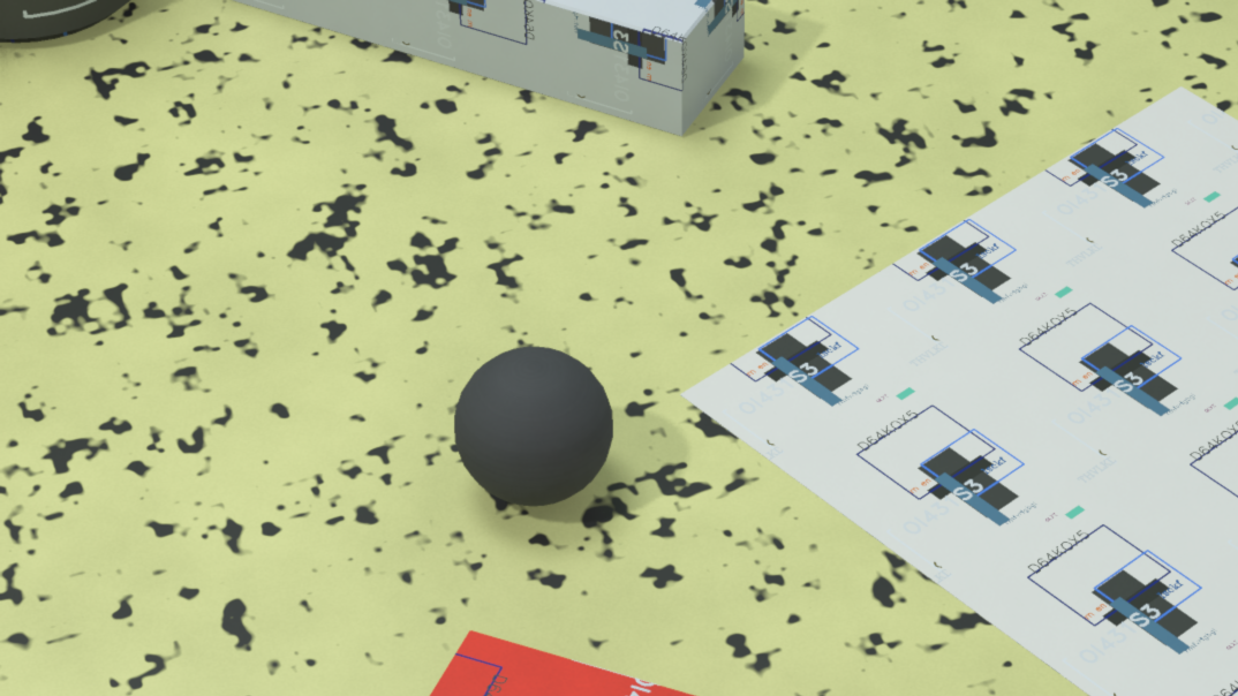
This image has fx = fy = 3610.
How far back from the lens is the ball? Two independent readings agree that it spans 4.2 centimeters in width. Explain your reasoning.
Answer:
Actual size = 4.2 cm (your figure)
Edges: (454, 426), (612, 426)
Size in the image = 612 - 454 = 158 px
Distance from the camera = focal length × actual size / size in the image = 3610 × 4.2 / 158 = 96.0 cm
